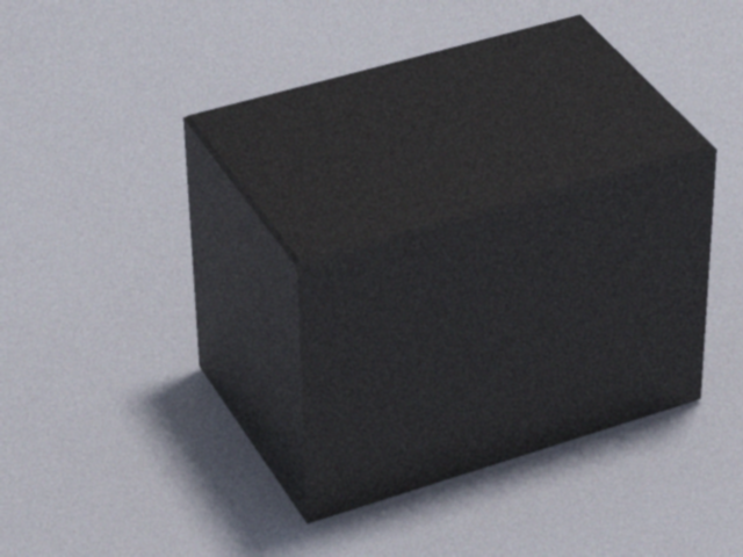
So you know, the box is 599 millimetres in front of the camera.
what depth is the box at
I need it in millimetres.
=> 599 millimetres
